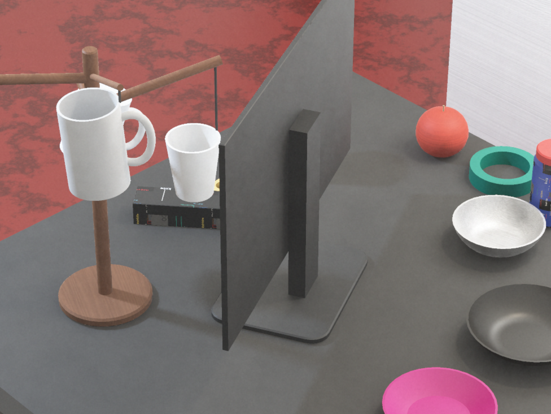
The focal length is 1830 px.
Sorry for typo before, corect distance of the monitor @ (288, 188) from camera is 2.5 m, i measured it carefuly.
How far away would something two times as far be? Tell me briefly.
It works out to 5 m.
